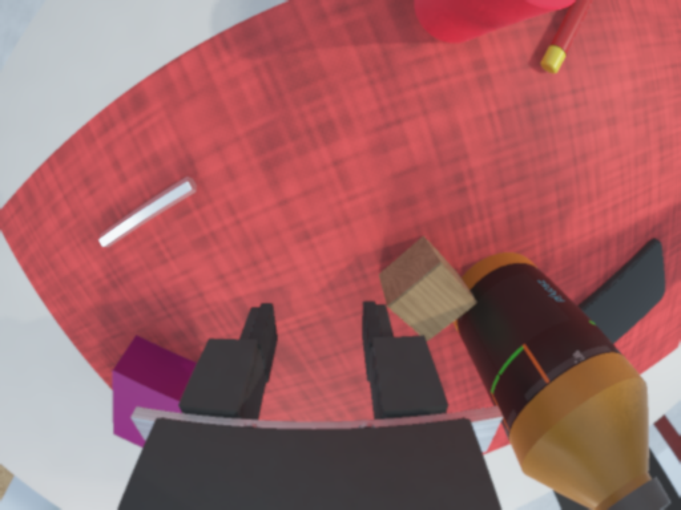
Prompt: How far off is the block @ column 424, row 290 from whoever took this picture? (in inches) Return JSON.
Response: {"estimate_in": 6.4}

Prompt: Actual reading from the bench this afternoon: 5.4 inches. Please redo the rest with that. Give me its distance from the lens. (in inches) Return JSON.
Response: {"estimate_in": 5.4}

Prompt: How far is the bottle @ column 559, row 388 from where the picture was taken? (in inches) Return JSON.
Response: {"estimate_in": 3.5}

